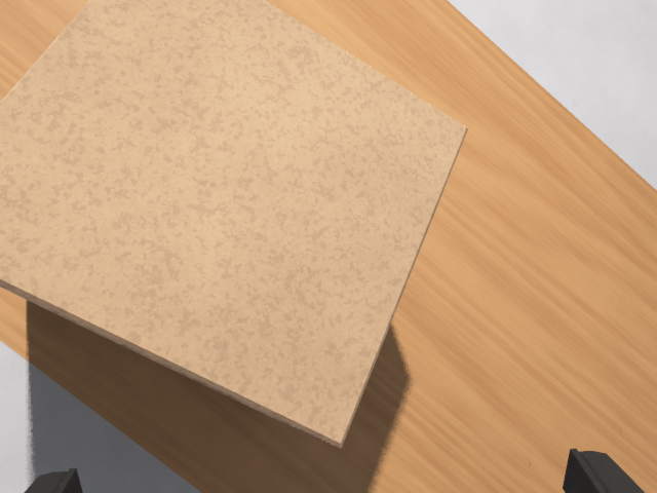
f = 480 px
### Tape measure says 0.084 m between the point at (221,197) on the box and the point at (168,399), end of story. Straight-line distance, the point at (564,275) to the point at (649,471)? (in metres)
0.083 m

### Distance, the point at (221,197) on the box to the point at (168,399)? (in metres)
0.084 m

